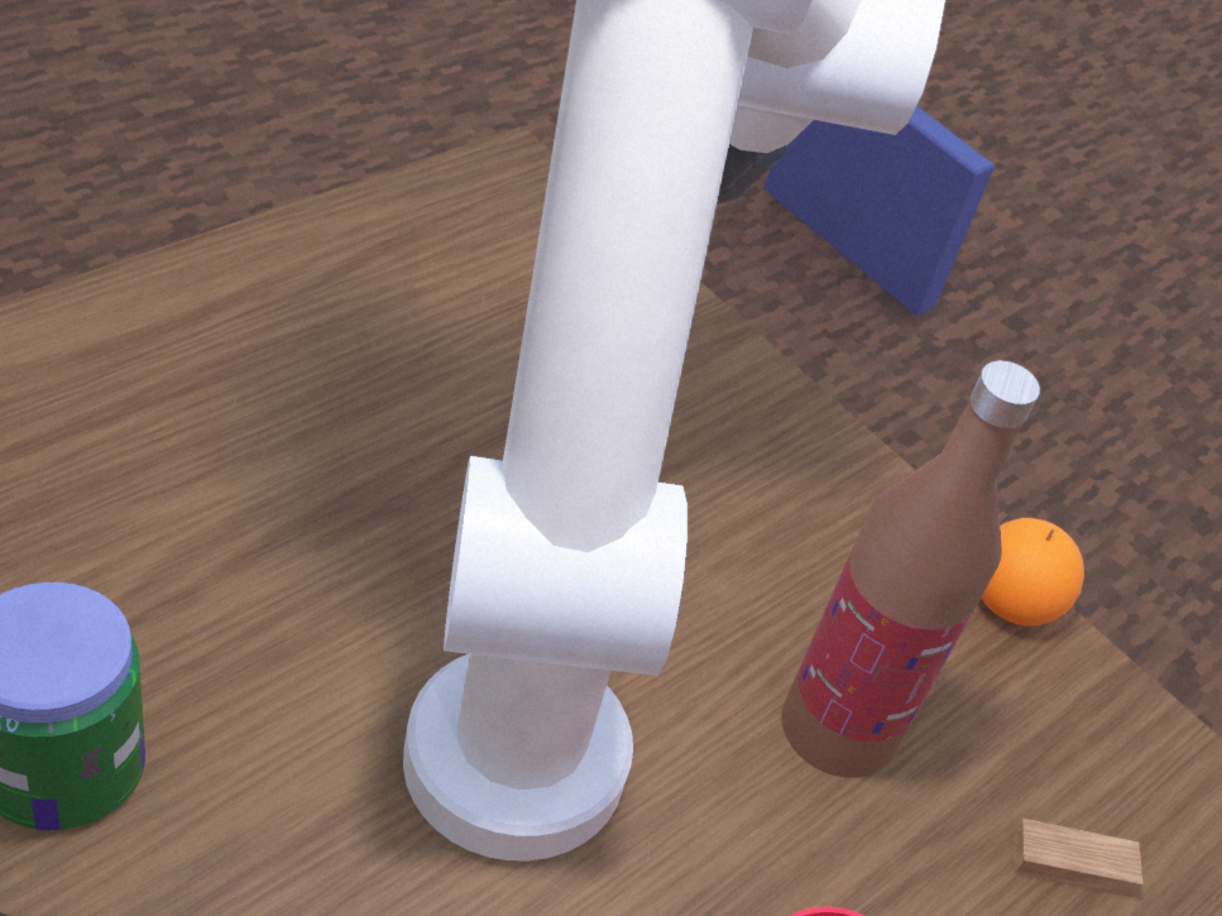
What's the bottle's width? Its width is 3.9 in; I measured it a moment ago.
3.9 in

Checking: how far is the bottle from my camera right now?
45.7 in

